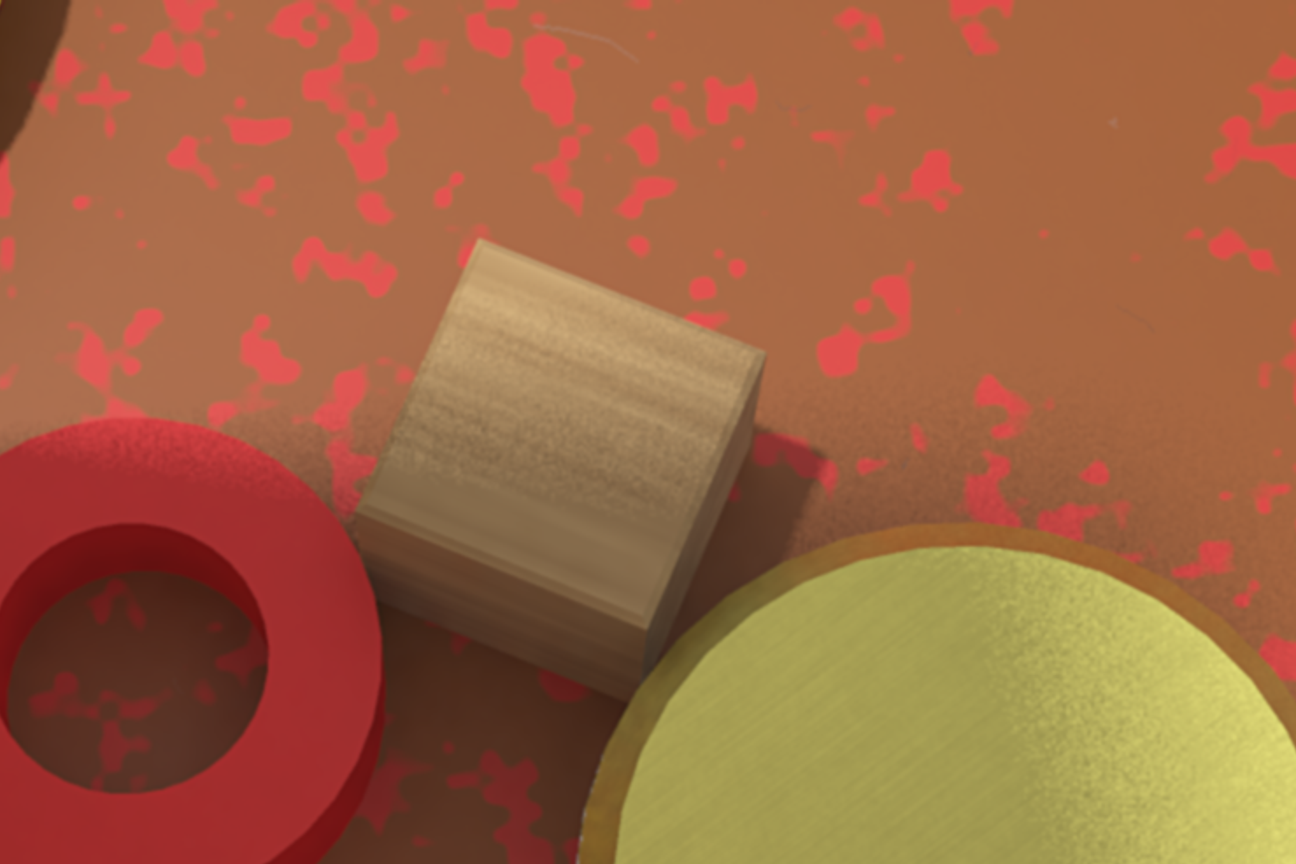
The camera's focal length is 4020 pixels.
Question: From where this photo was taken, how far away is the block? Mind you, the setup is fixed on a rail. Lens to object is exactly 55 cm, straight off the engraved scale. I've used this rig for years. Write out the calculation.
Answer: Distance = 55.0 cm (your figure)
No estimate is needed, so the answer is 55.0 cm.
